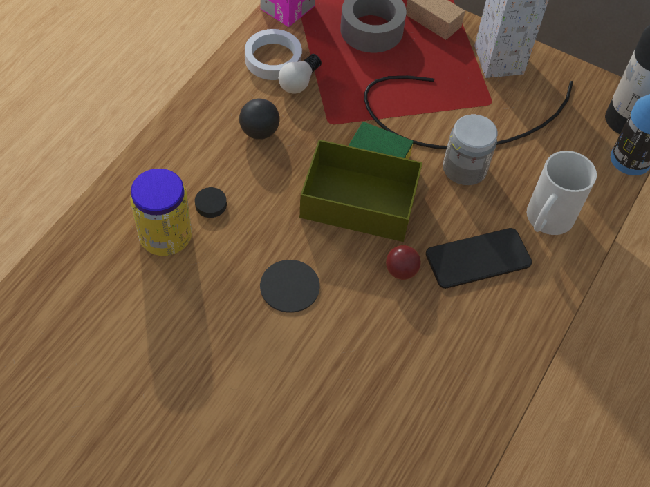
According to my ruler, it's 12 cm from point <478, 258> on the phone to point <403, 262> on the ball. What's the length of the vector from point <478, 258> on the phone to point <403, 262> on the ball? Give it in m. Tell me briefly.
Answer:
Between point <478, 258> on the phone and point <403, 262> on the ball, the distance is 0.12 metres.
